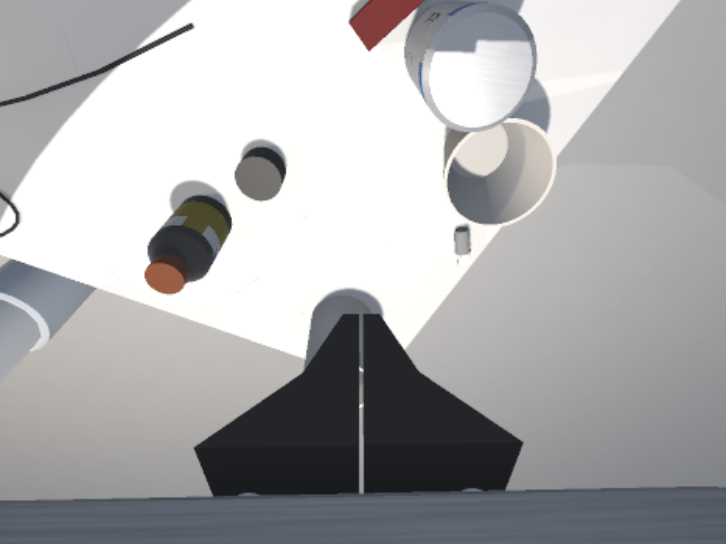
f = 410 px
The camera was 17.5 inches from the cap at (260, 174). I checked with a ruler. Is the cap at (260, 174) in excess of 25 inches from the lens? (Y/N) N
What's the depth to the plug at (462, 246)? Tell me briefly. 20.2 inches.
